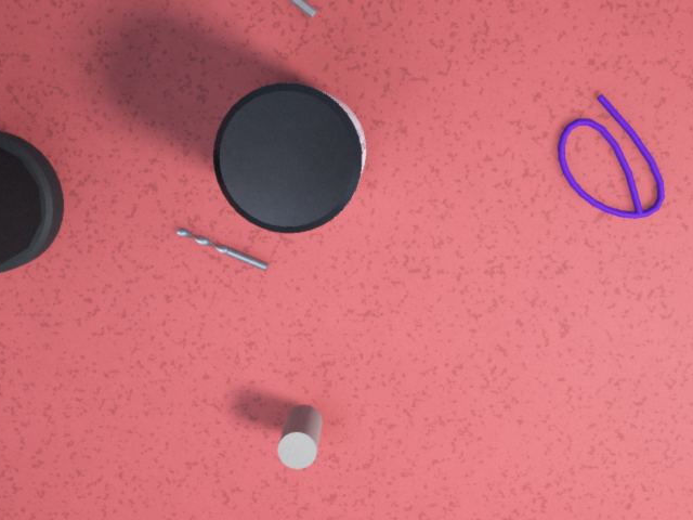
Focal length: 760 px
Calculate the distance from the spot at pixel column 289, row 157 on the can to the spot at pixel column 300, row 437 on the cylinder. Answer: 18.6 cm
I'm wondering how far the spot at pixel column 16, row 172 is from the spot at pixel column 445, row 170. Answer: 25.9 cm
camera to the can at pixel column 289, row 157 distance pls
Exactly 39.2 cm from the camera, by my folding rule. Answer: 39.2 cm
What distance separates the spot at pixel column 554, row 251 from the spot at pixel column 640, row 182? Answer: 7.1 cm
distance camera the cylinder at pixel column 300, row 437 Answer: 49.3 cm
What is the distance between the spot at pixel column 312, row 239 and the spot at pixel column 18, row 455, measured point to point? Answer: 26.8 cm
